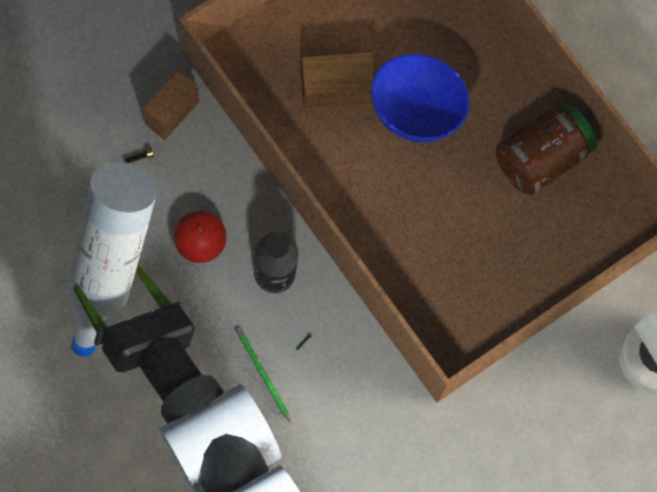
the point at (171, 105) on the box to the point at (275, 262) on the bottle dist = 0.27 m
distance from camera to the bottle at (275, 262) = 2.37 m
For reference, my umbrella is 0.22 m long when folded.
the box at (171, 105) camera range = 2.47 m
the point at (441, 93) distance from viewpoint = 2.53 m
